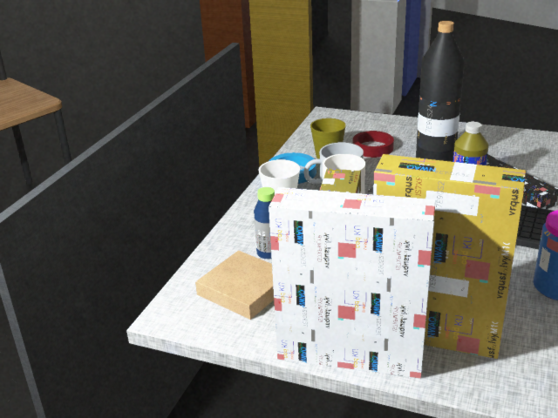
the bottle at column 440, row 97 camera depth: 58 in
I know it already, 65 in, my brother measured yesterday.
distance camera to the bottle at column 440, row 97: 65 in
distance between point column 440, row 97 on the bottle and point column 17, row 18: 202 in
